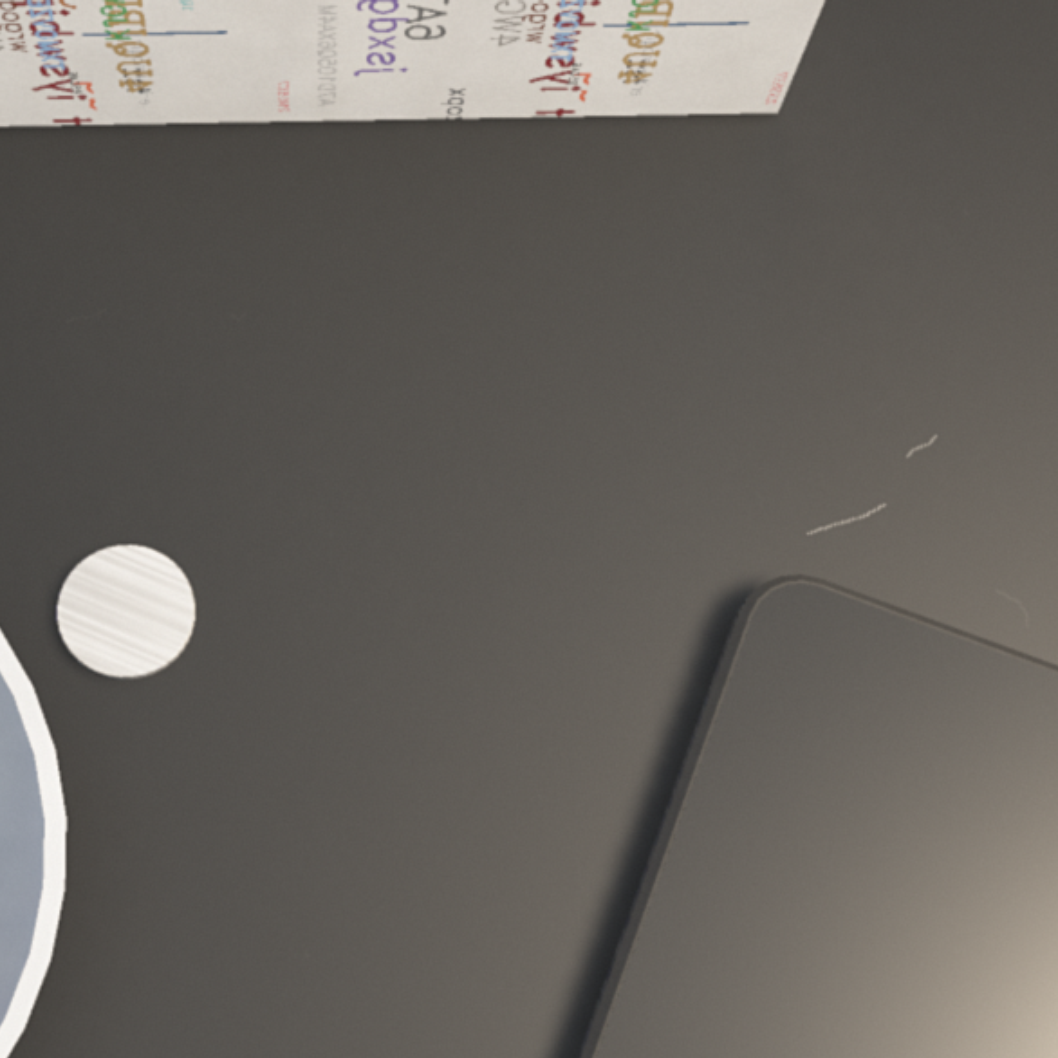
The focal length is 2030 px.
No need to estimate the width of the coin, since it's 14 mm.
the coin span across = 14 mm
